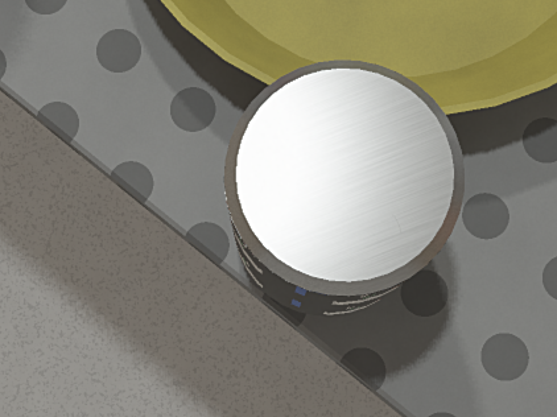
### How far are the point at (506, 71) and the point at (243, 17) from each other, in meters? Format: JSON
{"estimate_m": 0.109}

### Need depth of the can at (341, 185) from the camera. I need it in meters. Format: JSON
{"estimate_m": 0.324}

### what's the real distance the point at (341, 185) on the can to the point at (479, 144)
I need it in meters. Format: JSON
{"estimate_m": 0.133}

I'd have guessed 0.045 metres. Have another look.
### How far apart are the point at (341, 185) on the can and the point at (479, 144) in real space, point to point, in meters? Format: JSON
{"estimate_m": 0.133}

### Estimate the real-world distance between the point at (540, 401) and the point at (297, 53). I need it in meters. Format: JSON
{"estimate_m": 0.171}

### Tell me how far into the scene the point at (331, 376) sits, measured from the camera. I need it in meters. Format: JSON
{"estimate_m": 1.244}

